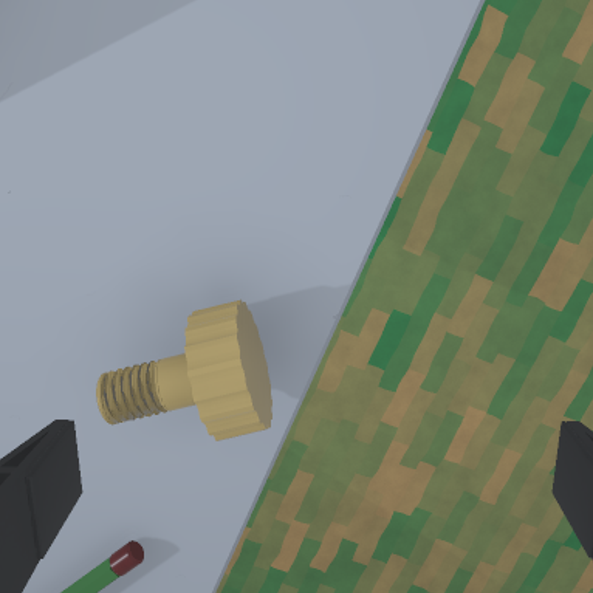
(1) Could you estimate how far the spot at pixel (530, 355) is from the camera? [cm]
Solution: The spot at pixel (530, 355) sits about 127.4 centimeters away.
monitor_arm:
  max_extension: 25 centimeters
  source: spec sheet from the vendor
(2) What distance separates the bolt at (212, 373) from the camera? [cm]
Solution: 19.9 centimeters or so.
